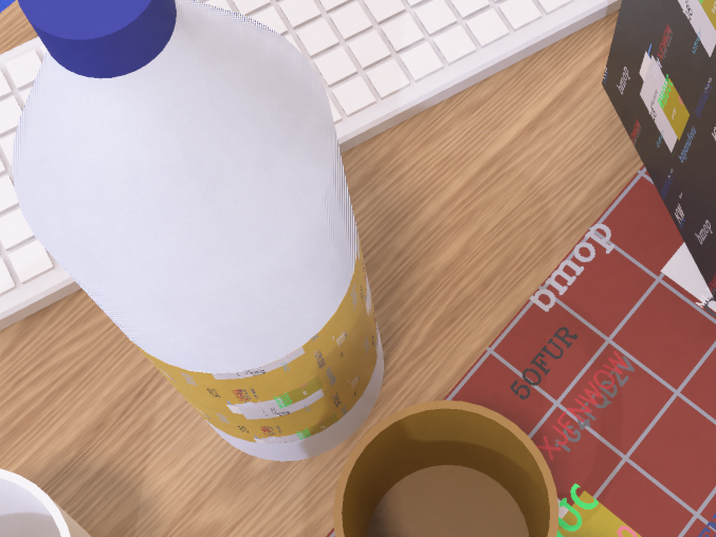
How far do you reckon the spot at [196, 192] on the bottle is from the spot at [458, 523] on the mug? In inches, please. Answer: 10.5
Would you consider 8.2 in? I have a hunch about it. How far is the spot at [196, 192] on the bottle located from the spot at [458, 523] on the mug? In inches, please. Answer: 10.5
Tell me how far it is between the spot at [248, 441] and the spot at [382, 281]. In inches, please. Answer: 4.2
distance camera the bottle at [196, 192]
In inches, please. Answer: 11.1
